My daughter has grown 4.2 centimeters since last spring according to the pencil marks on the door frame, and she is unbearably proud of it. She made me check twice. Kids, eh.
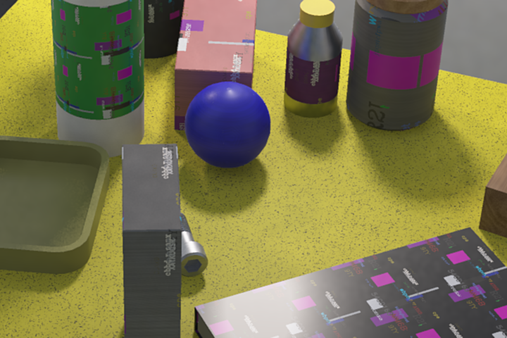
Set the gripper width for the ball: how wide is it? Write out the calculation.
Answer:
Distance: about 121.2 cm
Endpoints: (197, 155), (258, 94)
Span in the image = sqrt((258 - 197)^2 + (155 - 94)^2) = 86 px
Focal length: about 1450 px
Real span = distance * span in the image / focal length = 121.2 * 86 / 1450 = 7.2 cm
